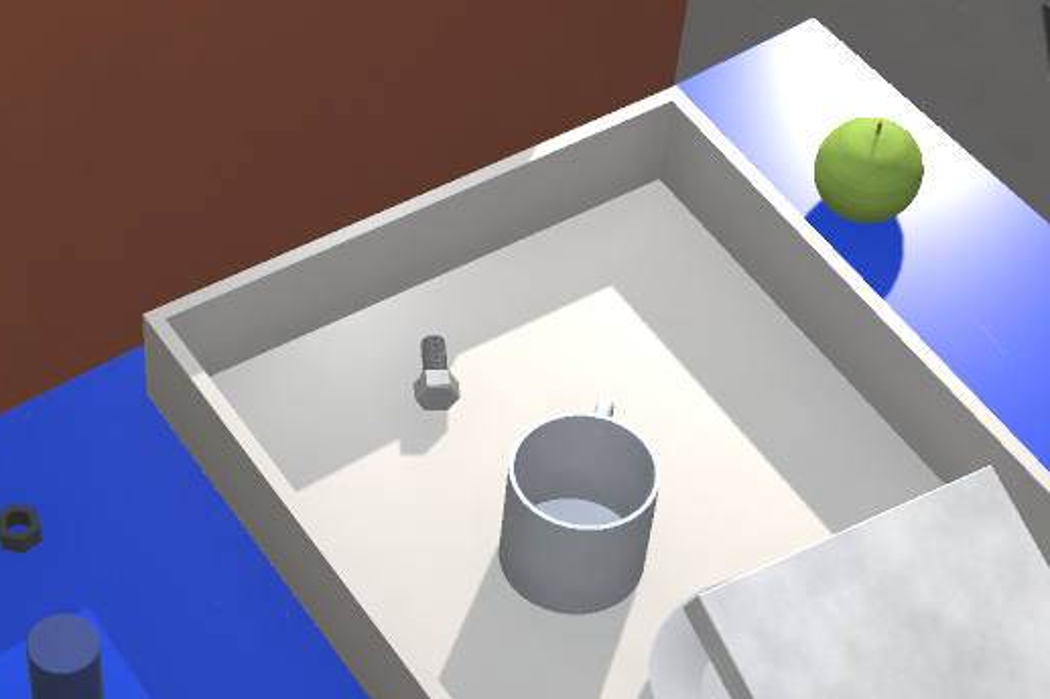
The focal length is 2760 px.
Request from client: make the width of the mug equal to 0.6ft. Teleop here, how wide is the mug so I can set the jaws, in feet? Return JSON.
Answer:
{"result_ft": 0.3}
